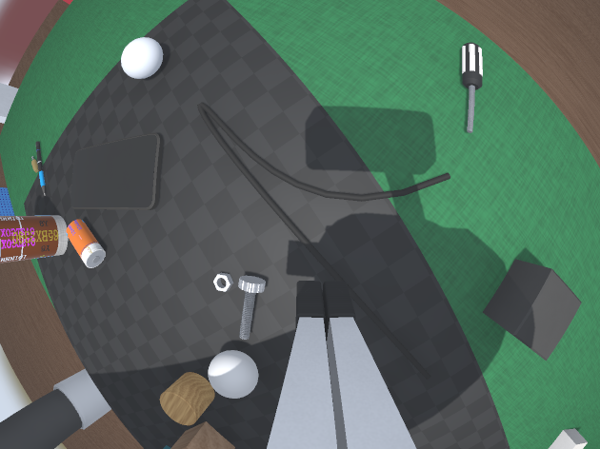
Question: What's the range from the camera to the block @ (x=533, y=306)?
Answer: about 116 mm

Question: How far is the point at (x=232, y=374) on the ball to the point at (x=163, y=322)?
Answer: about 95 mm

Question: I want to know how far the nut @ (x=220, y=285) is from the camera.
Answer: about 198 mm

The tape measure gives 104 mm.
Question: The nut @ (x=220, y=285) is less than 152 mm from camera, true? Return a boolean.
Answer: true

